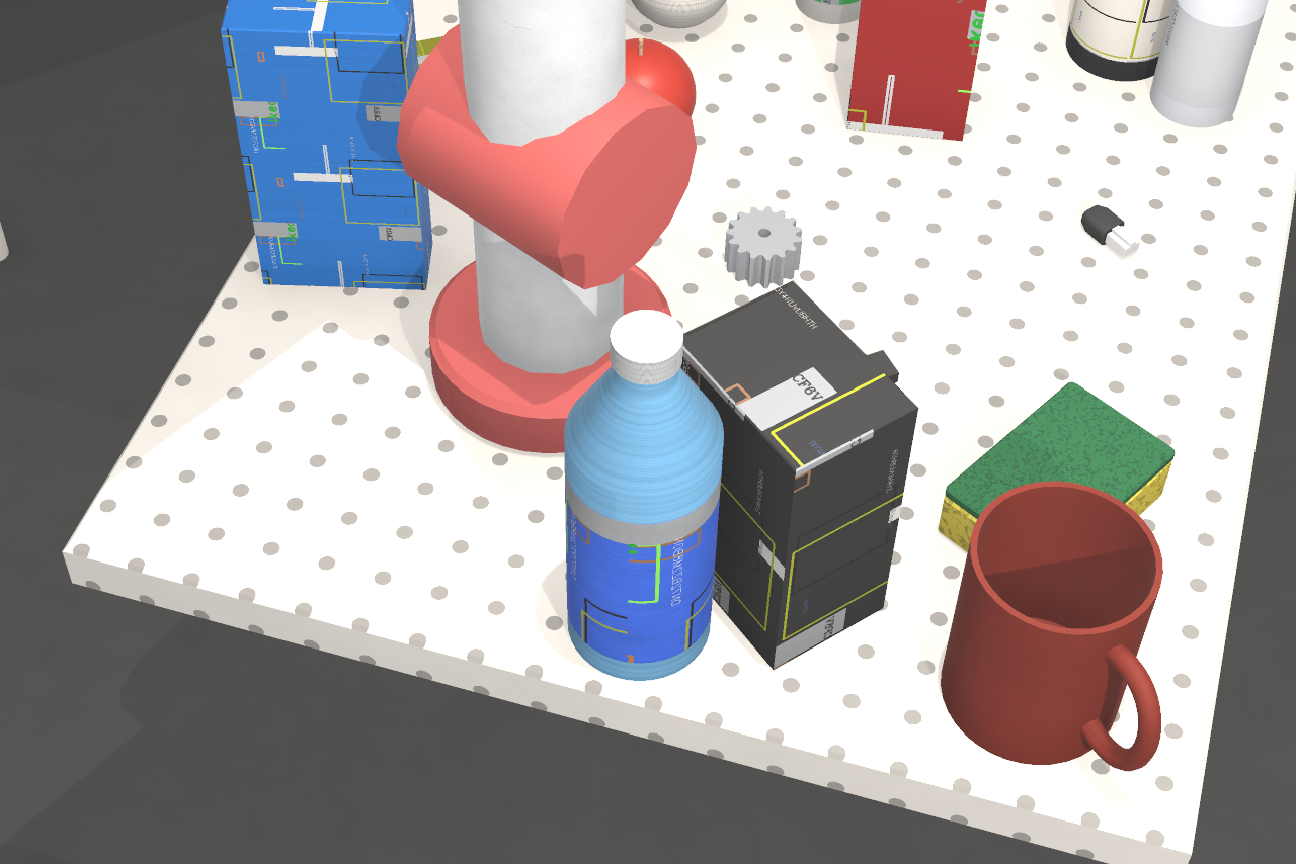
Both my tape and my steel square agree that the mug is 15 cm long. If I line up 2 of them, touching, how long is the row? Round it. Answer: It works out to 30 cm.
